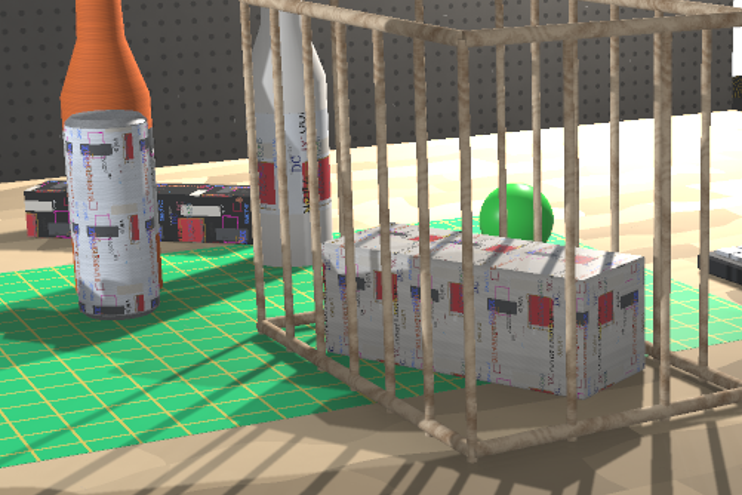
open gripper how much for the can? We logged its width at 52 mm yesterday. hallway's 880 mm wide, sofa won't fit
52 mm
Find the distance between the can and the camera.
1146 mm
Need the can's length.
139 mm
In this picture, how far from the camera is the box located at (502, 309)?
1013 mm
